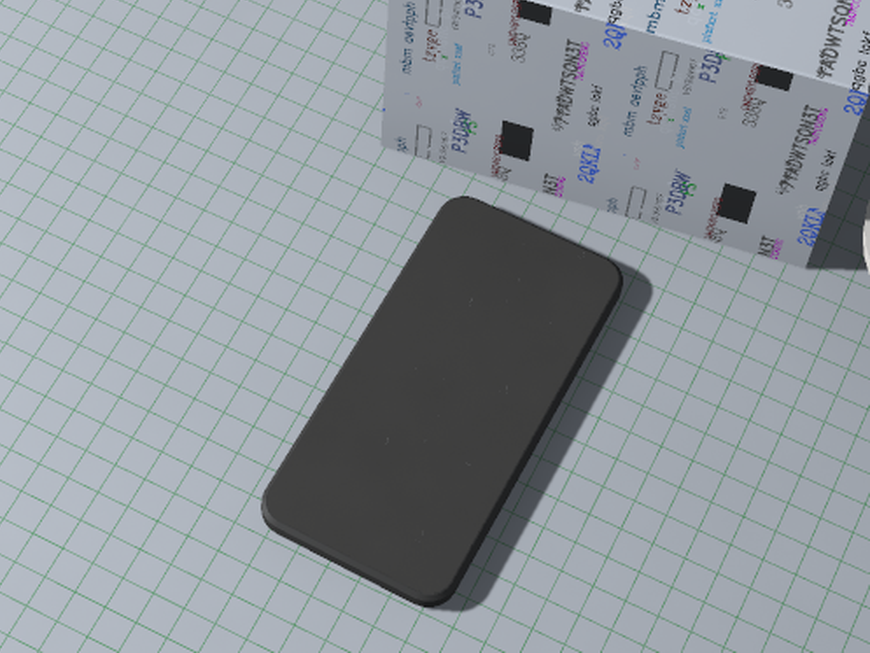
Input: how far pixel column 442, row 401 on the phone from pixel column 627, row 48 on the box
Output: approx. 135 mm
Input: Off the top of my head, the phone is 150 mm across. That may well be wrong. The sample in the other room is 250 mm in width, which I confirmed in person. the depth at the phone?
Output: approx. 761 mm
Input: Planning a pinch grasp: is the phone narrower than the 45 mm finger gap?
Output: no
